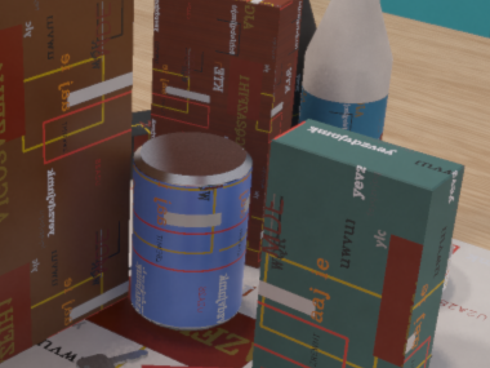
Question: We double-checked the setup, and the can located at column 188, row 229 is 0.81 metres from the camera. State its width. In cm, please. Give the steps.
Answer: Depth = 81.0 cm (as stated)
Edges: (131, 229), (246, 232)
Span in pixels = √((246 − 131)² + (232 − 229)²) = 115 px
Focal length ≈ 1100 px
Real span = depth × span in pixels ÷ focal length = 81.0 × 115 ÷ 1100 = 8.5 cm
